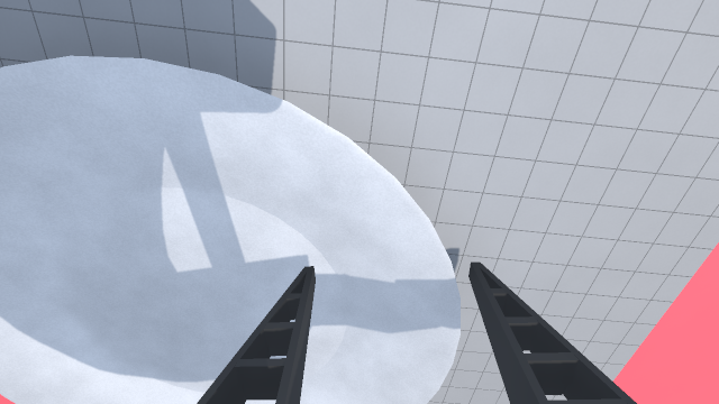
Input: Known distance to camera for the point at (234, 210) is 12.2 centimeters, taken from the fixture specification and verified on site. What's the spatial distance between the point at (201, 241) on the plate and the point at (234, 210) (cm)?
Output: Roughly 2 centimetres.
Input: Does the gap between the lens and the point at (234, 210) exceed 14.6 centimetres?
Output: No.
